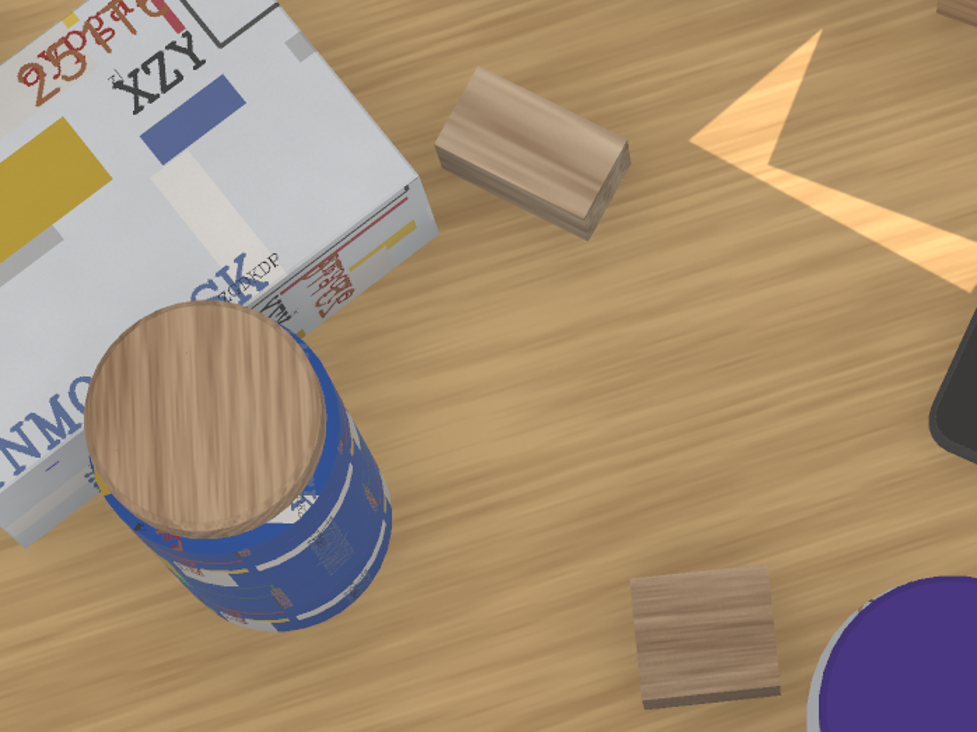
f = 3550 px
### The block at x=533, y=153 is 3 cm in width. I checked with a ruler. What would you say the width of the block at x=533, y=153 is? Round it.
3 cm.

